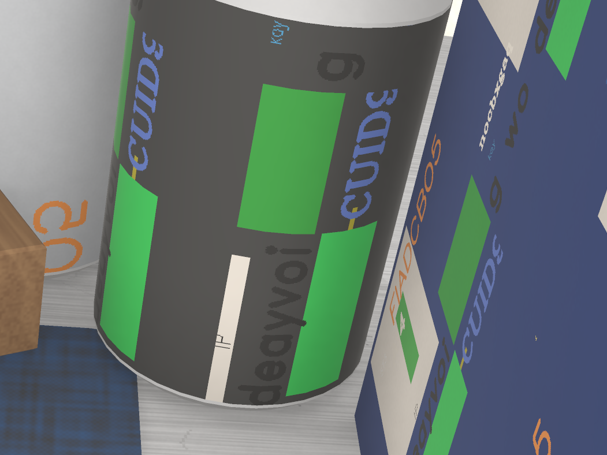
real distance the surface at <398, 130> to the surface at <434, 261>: 3.8 cm
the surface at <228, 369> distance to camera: 29.6 cm
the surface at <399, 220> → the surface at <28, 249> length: 15.6 cm
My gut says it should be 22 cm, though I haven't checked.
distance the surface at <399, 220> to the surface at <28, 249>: 15.6 cm
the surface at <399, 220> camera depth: 41.5 cm
